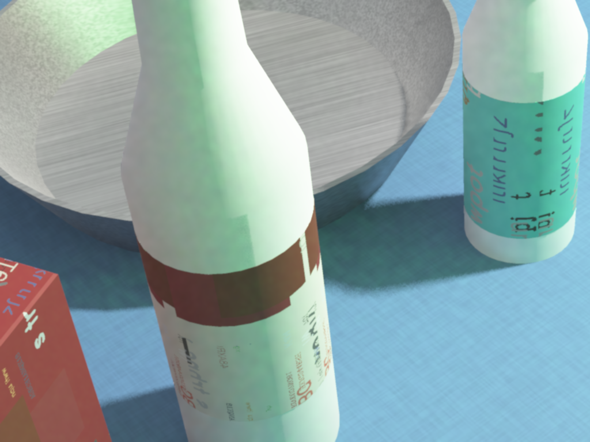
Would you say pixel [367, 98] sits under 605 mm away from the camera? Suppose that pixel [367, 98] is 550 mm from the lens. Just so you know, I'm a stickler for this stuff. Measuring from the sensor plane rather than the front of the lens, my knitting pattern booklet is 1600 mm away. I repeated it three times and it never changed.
yes

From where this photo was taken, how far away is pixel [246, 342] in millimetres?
366 mm

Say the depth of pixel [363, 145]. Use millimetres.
528 mm

